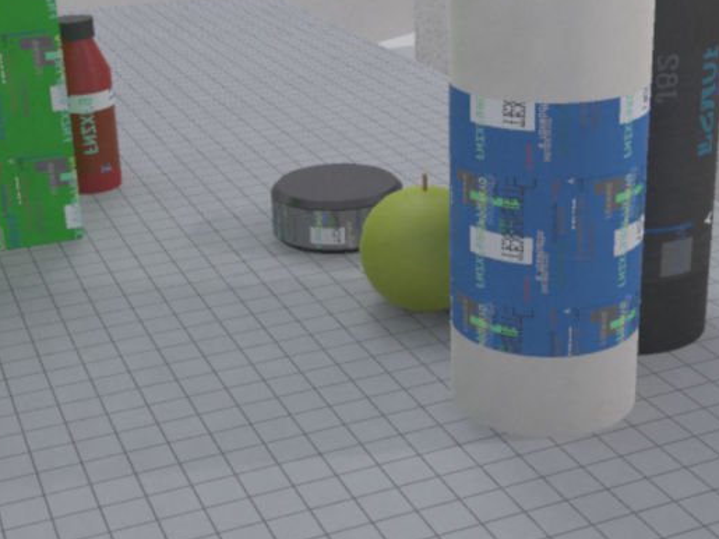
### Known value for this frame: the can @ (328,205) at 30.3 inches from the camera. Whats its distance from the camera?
No need to estimate: it's 30.3 inches.

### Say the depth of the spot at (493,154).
It's 20.8 inches away.

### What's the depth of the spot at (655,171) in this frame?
That's 23.8 inches.

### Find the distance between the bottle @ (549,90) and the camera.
That's 20 inches.

